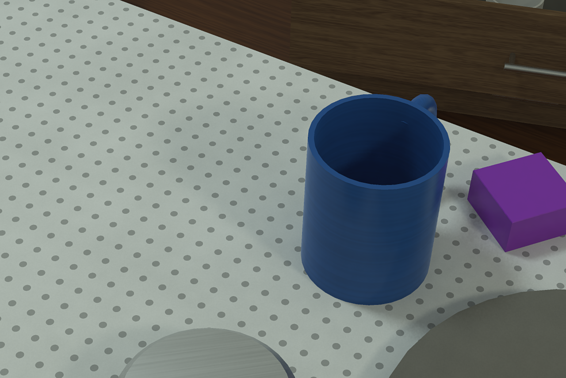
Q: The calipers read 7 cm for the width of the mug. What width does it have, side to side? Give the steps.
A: True size ≈ 7.0 cm (as stated)
Answer: 7.0 cm
